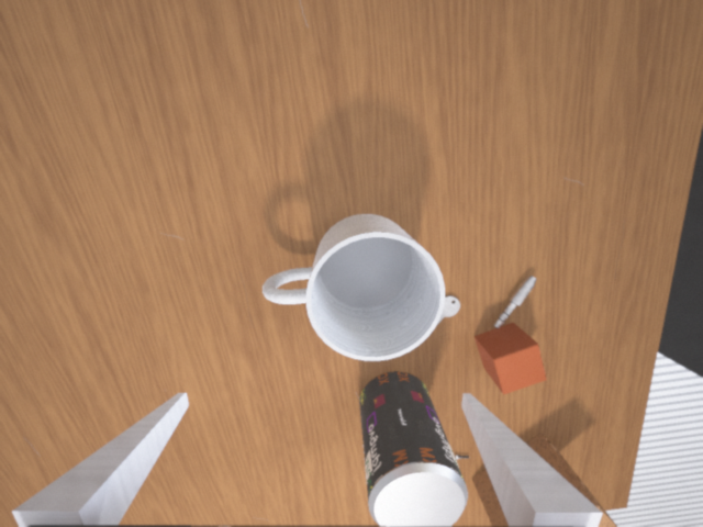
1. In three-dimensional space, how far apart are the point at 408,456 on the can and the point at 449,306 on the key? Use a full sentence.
Taking depth into account, the point at 408,456 on the can and the point at 449,306 on the key are 13.3 cm apart.
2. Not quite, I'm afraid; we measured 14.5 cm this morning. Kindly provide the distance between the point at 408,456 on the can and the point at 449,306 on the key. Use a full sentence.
A straight line from the point at 408,456 on the can to the point at 449,306 on the key would be 14.5 cm long.
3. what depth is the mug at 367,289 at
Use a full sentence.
Relative to the camera, the mug at 367,289 sits at a depth of 30.6 cm.
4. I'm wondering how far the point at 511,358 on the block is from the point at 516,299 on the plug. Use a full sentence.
From the point at 516,299 on the plug to the point at 511,358 on the block it is 6 cm.
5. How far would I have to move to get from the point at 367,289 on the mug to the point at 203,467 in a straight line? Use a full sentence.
The segment joining the point at 367,289 on the mug and the point at 203,467 has a length of 30.7 cm.
